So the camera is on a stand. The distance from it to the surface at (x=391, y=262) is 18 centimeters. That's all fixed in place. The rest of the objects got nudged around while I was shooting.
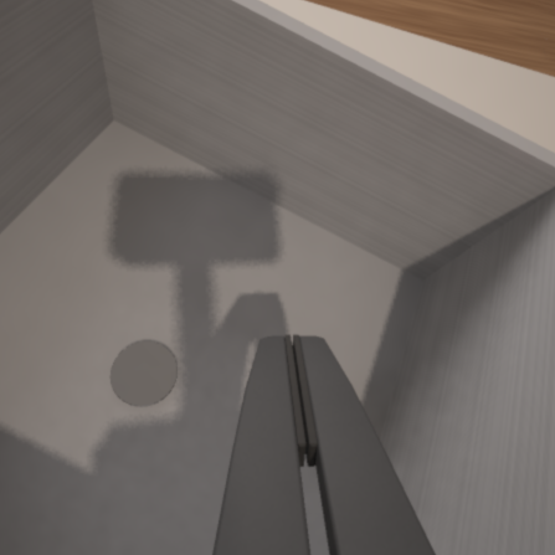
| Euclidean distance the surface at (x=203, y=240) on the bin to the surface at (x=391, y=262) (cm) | 9 |
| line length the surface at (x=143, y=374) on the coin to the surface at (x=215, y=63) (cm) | 11 |
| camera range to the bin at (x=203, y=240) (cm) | 16 |
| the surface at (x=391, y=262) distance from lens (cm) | 18 |
